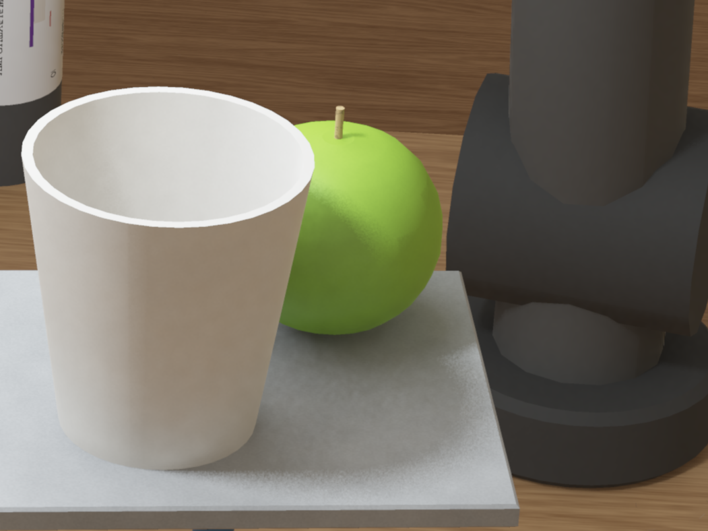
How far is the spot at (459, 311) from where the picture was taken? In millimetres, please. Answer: About 1291 mm.
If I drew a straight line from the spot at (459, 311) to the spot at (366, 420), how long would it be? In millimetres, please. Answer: Estimated: 73 mm.
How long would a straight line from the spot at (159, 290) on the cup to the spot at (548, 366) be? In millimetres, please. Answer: roughly 478 mm
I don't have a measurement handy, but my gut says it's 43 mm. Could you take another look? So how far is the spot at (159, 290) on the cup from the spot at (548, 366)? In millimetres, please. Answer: About 478 mm, straight-line.
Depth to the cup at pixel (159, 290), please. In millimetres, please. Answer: Close to 1161 mm.
